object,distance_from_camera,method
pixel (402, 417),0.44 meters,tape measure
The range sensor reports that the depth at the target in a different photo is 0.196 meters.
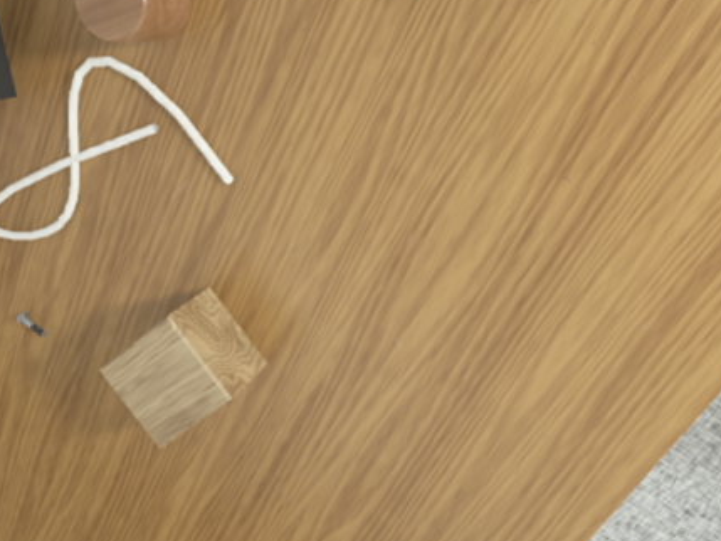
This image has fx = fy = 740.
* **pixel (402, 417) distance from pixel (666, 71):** 0.232 meters
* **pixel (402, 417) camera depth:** 0.44 meters
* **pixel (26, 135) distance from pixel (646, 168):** 0.366 meters
